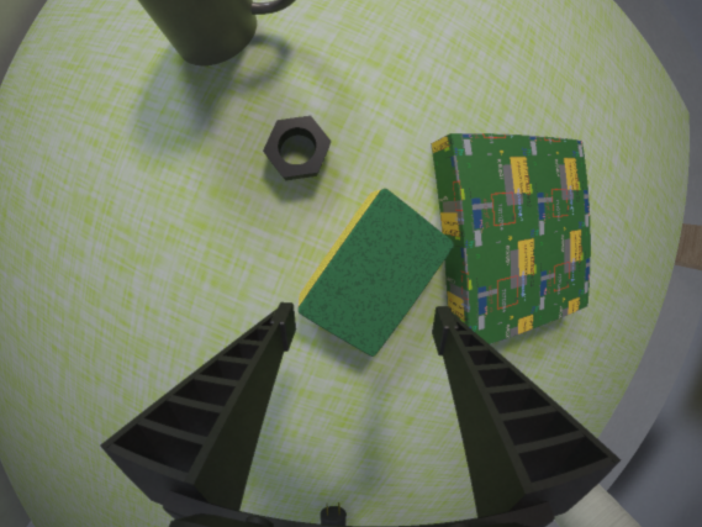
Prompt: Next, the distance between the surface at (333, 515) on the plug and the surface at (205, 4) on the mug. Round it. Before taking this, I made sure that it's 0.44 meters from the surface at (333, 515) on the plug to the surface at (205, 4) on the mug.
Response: 0.44 meters

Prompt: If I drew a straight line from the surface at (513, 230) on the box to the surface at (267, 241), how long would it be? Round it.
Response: 0.18 meters

